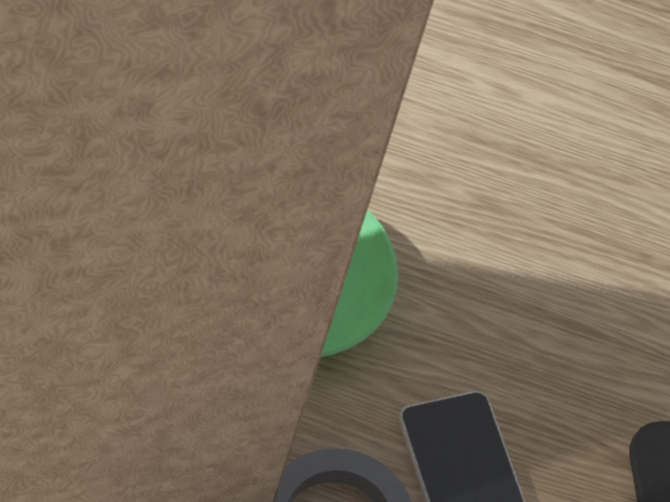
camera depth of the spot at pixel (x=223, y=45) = 55cm
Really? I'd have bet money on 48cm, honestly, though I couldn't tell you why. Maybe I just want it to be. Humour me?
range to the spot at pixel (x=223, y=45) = 55cm
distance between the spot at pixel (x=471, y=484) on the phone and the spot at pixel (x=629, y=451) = 13cm
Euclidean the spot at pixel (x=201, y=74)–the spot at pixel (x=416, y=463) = 65cm
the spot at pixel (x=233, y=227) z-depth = 67cm
